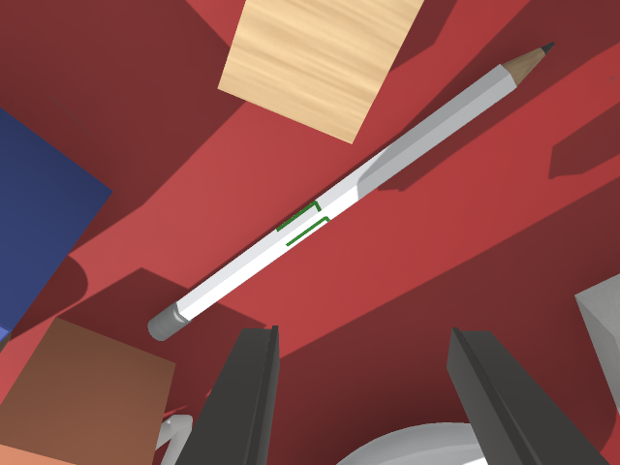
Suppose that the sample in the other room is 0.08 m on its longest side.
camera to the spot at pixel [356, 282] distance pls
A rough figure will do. 0.14 m
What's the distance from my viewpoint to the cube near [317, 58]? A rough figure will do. 0.08 m
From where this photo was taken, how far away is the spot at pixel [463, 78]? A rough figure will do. 0.11 m
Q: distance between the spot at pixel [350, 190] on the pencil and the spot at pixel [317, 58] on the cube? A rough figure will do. 0.04 m
